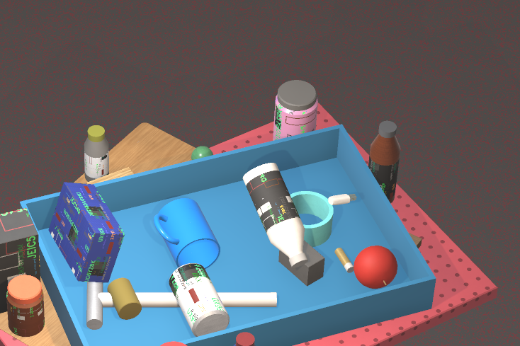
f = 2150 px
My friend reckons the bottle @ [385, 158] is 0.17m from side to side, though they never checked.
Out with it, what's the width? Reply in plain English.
Width-wise, the bottle @ [385, 158] comes in at 0.05m.

